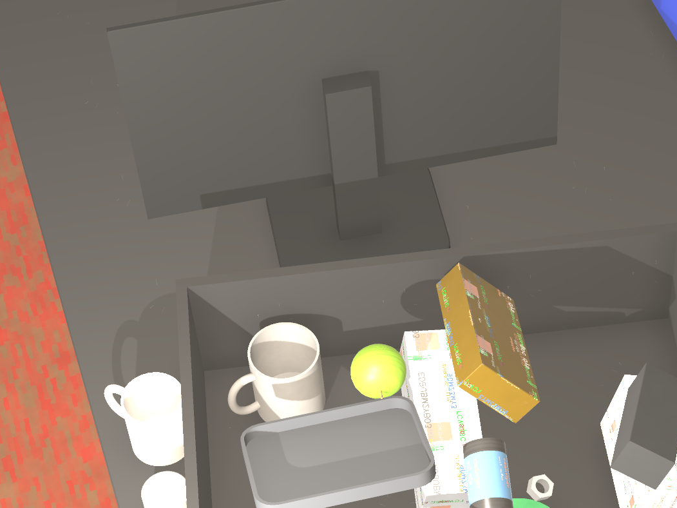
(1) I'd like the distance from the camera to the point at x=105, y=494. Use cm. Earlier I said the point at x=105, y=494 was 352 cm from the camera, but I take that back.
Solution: Around 318 cm.
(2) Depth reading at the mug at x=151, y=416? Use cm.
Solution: Looks like 233 cm.
